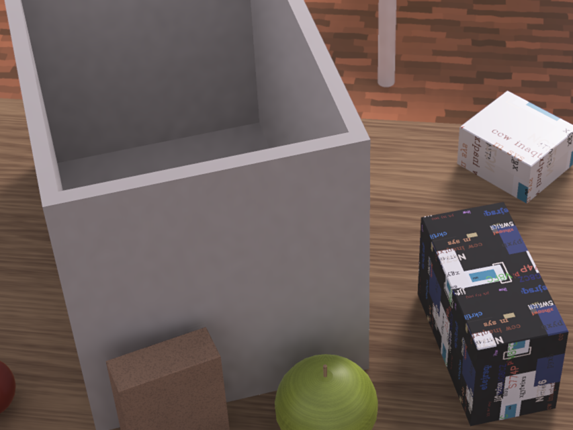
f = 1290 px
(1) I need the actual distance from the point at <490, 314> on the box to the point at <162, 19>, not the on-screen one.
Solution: 14.6 inches
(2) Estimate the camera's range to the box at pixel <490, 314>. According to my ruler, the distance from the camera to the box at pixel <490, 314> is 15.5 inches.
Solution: 15.5 inches
